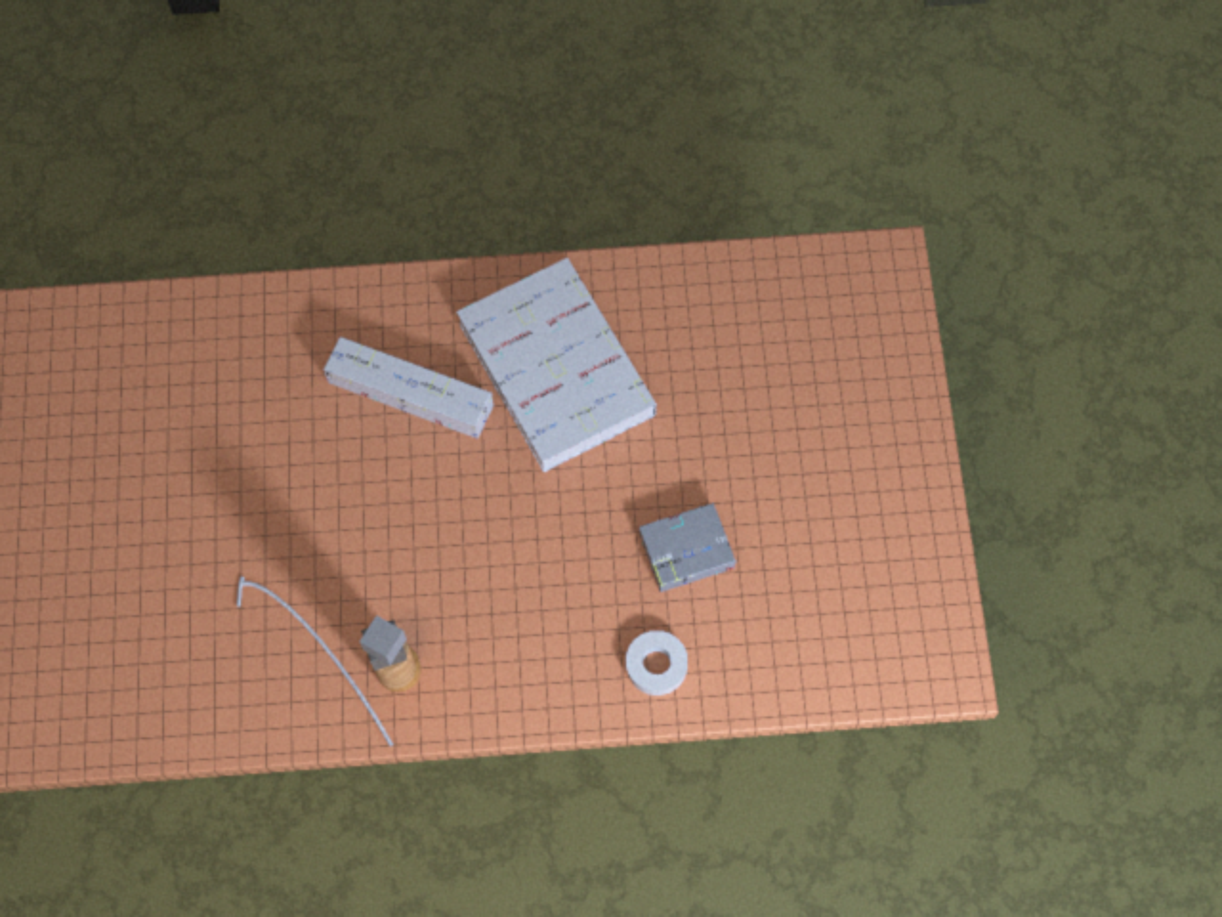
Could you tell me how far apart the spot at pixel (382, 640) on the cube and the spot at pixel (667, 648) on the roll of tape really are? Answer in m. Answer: 0.33 m
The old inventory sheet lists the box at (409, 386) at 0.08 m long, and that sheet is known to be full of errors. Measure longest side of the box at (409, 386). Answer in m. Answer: 0.2 m
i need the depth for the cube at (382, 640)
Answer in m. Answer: 1.88 m
